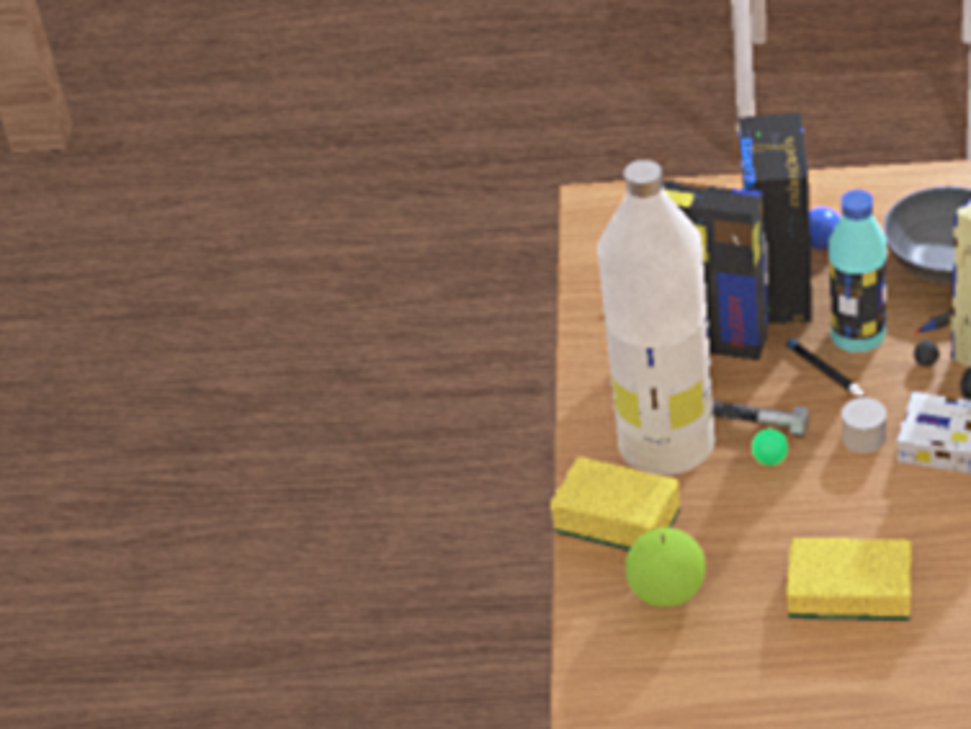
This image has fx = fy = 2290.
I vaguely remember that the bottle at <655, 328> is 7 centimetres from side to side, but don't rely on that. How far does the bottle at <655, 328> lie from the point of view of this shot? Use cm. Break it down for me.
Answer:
True size: about 8.4 cm
Edge pixels: (607, 322), (705, 312)
Apparent size = sqrt((705 - 607)^2 + (322 - 312)^2) = 99 px
Depth = focal length * true size / apparent size = 2290 * 8.4 / 99 = 194.3 cm
